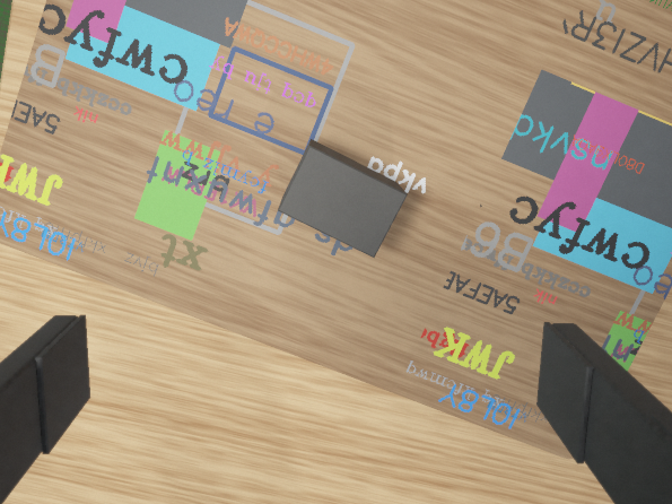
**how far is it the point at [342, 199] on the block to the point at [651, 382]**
10 in

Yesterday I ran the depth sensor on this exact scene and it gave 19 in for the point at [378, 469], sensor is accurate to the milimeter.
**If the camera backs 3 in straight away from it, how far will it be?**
22 in

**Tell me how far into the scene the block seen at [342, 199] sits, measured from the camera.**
15 in

